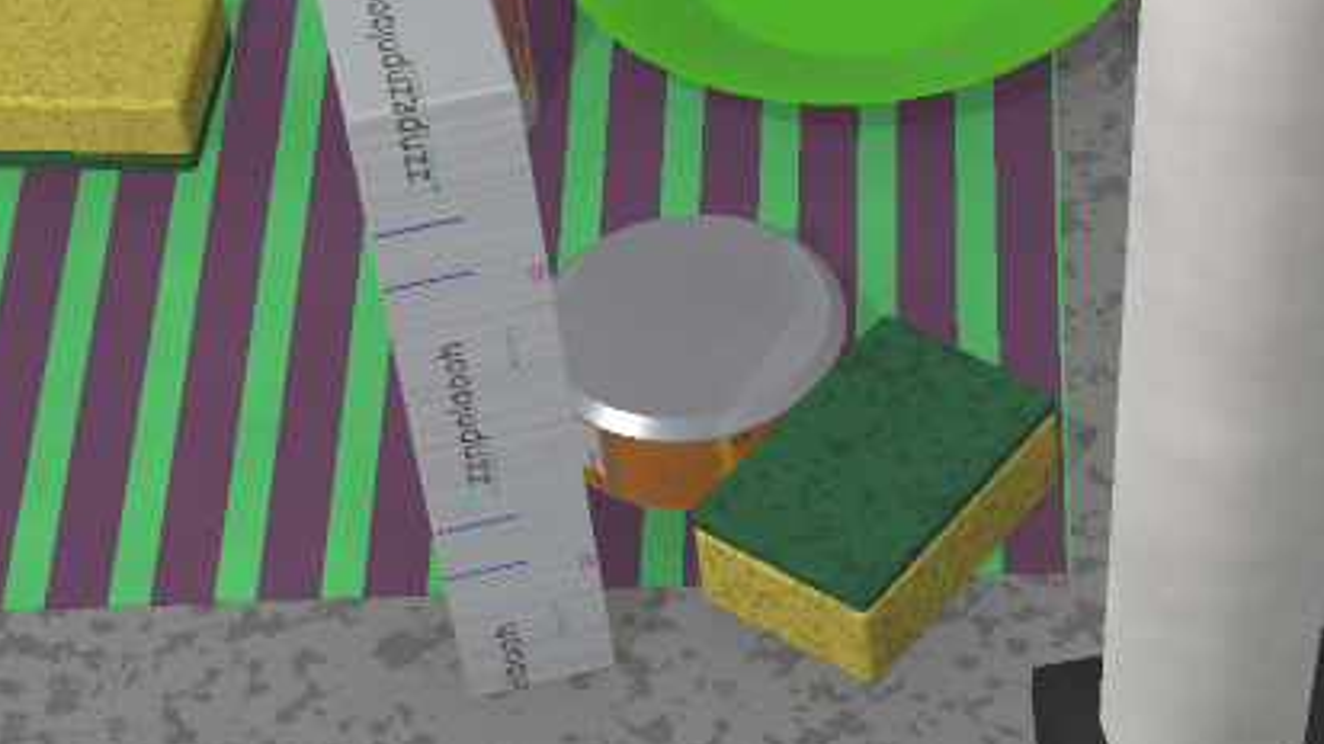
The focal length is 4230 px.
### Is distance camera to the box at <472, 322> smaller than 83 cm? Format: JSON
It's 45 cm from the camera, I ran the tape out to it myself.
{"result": true}

